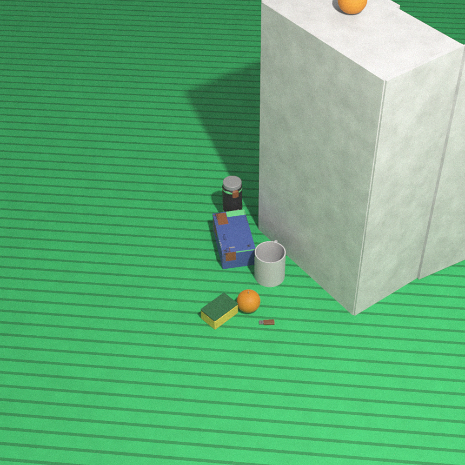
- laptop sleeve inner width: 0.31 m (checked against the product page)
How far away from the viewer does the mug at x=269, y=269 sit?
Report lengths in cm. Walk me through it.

Real size ≈ 12.8 cm
Endpoints: (269, 286), (270, 241)
Apparent size = sqrt((270 - 269)^2 + (286 - 241)^2) = 45 px
Focal length ≈ 830 px
Distance from the camera = focal length * real size / apparent size = 830 * 12.8 / 45 = 236.1 cm
